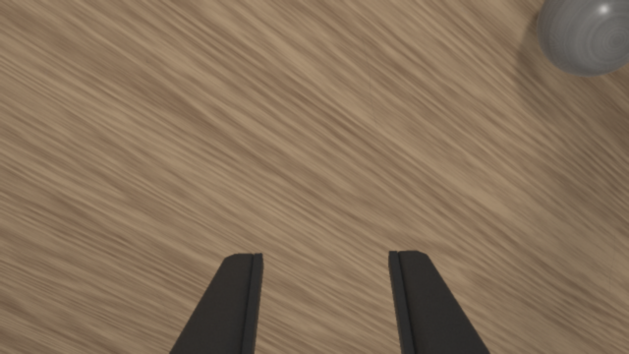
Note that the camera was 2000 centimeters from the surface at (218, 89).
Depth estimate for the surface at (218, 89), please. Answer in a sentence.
I think there's been a mix-up: it looks like 42 centimeters, not 2000 centimeters.
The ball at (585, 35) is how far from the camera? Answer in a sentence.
It's 34.3 centimeters away.
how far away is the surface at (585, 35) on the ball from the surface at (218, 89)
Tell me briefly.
24.5 centimeters or so.
